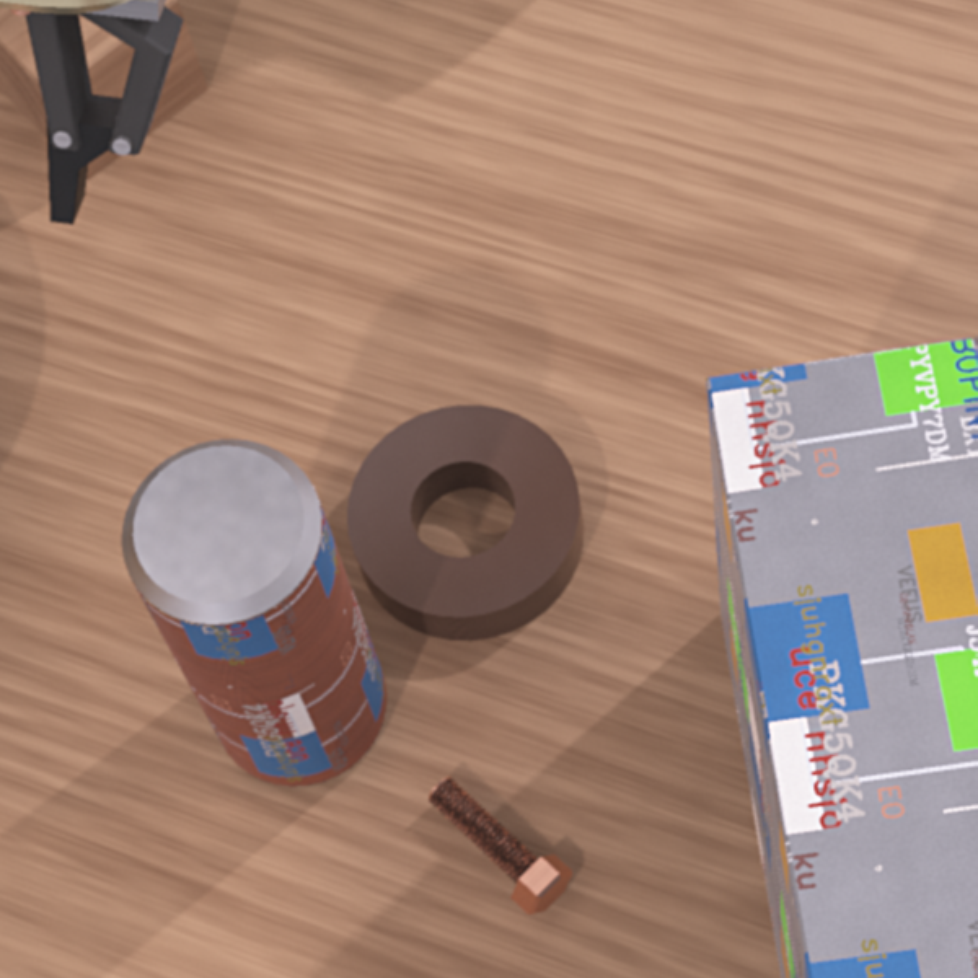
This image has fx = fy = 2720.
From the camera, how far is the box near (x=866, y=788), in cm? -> 63cm.
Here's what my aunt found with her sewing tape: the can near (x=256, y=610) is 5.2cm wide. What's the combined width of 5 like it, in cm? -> 26cm.
